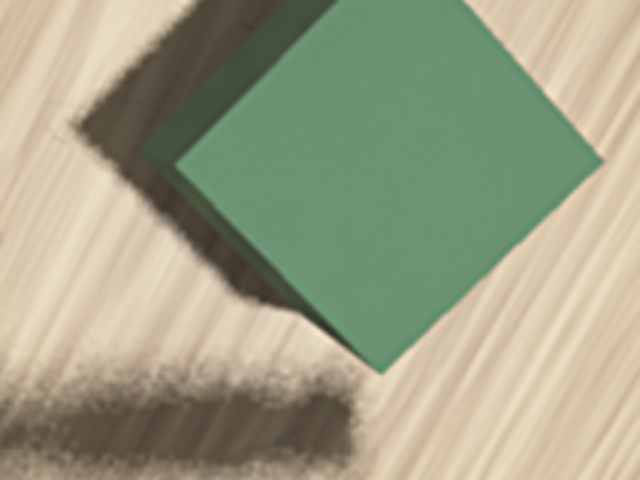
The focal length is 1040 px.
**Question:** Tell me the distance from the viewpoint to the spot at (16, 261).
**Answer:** 16.8 cm

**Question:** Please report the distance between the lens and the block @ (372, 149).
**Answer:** 14 cm

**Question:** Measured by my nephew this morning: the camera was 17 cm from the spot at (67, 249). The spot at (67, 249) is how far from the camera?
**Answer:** 17 cm

